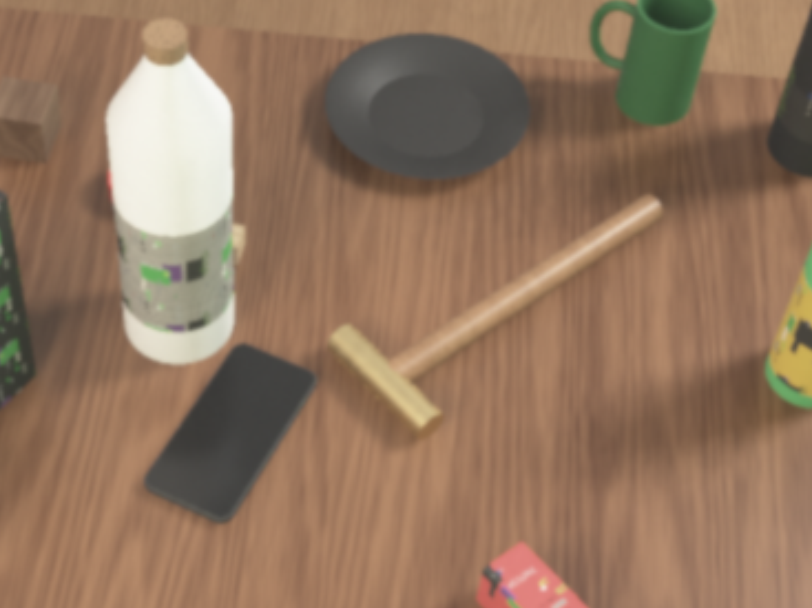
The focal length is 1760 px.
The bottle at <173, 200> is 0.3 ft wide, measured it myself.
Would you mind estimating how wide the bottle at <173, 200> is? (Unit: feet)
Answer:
0.3 ft
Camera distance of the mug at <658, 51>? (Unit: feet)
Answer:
Roughly 5.4 ft
